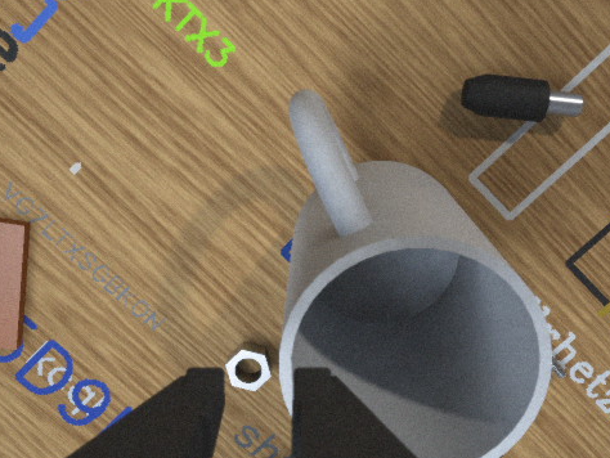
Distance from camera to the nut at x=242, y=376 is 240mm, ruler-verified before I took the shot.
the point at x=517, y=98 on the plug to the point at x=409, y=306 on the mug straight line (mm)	76
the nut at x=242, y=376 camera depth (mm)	240
